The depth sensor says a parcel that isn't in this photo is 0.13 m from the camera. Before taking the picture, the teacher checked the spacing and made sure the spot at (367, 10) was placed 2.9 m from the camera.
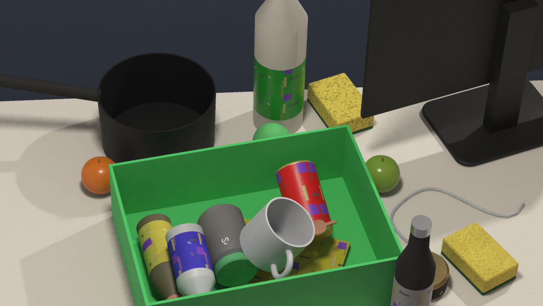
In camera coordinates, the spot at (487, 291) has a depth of 2.3 m.
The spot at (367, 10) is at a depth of 2.9 m.
